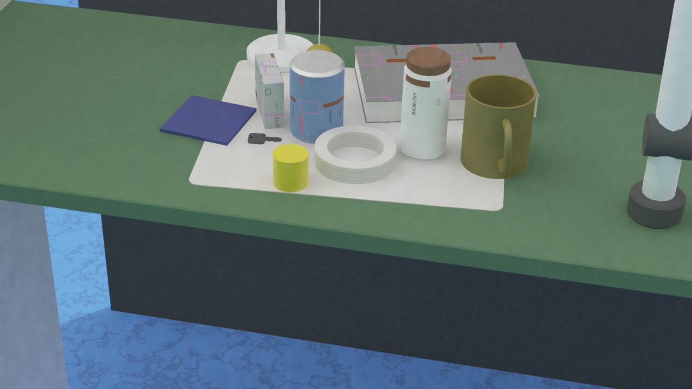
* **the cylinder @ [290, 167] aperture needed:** 0.05 m
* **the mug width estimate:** 0.09 m
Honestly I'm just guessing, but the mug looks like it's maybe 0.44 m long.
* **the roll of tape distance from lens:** 1.62 m
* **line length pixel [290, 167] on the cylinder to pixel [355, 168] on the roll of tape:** 0.09 m
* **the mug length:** 0.14 m
